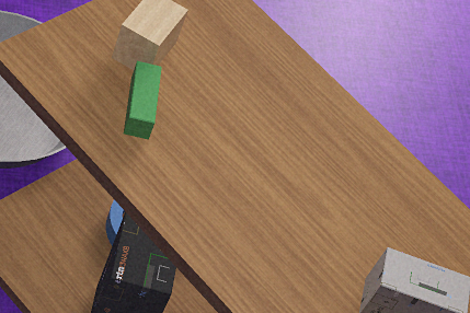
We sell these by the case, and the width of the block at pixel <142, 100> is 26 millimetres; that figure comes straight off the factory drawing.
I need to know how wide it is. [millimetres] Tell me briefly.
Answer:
26 millimetres
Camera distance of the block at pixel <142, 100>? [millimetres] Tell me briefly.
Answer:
1118 millimetres.
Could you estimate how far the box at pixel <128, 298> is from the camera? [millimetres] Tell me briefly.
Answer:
That's 1221 millimetres.
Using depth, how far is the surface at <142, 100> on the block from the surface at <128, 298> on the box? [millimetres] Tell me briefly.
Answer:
I get 210 millimetres.
